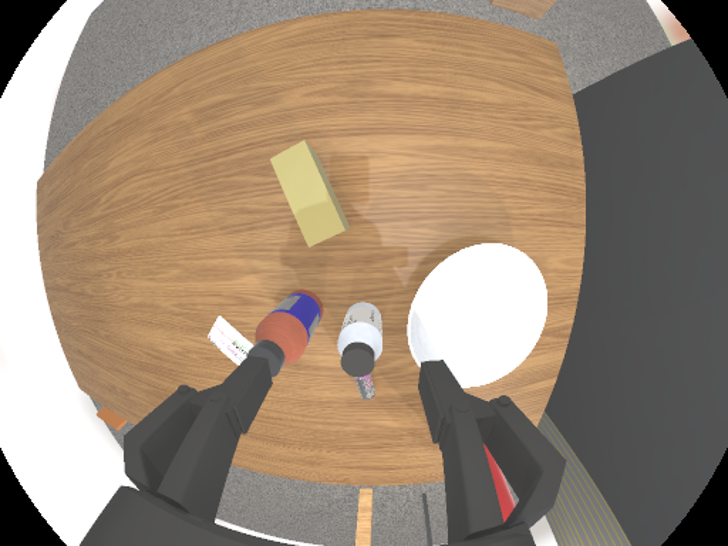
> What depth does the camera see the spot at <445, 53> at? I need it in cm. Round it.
22
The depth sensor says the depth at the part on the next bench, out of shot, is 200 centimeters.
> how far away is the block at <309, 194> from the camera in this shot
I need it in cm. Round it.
23
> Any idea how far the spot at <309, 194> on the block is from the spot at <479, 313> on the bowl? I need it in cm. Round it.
25
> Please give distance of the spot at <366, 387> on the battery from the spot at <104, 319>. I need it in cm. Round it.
60
